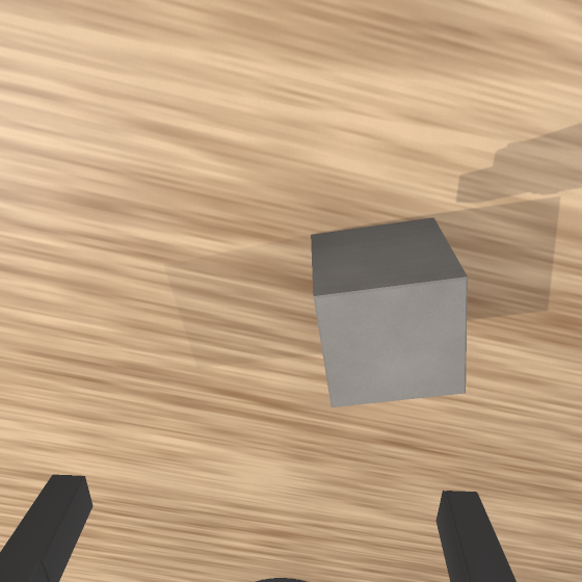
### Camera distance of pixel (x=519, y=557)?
Its depth is about 40cm.

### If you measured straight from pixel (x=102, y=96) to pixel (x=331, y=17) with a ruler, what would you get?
Roughly 10cm.

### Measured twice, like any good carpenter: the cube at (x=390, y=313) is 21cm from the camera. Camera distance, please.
The depth is 21cm.

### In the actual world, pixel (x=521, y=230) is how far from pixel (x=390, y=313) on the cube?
I get 10cm.

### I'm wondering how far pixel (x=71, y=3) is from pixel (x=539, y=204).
23cm

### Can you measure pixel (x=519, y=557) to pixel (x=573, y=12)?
I get 37cm.

